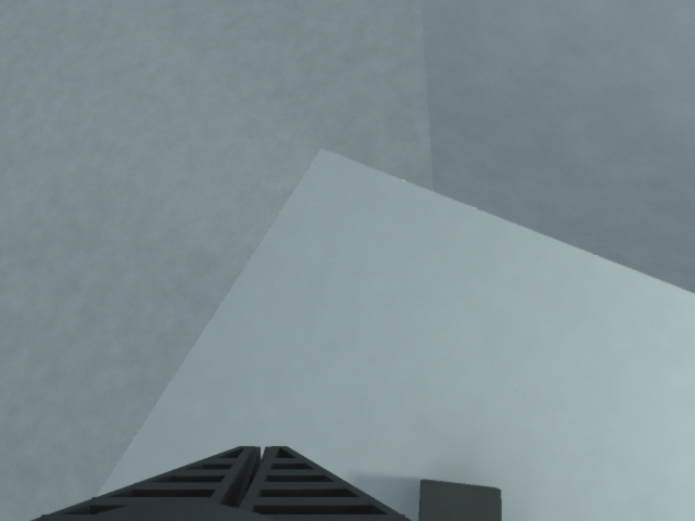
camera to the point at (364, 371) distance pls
450 mm
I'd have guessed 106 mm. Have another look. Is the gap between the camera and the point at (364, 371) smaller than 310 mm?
no
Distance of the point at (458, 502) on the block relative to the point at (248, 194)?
1360 mm
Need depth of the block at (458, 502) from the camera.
354 mm
